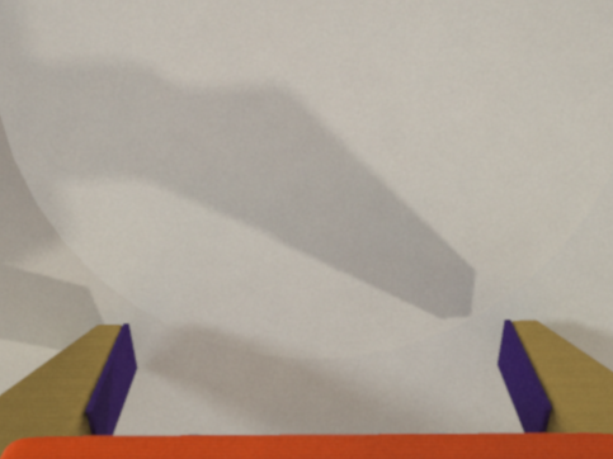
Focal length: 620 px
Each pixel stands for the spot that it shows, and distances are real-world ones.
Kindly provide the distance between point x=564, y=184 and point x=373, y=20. 2.1 inches
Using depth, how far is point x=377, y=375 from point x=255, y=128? 2.7 inches
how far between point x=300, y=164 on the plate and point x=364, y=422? 2.7 inches
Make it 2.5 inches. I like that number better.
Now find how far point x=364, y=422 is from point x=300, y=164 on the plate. 2.7 inches
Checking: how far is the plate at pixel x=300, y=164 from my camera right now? 5.1 inches
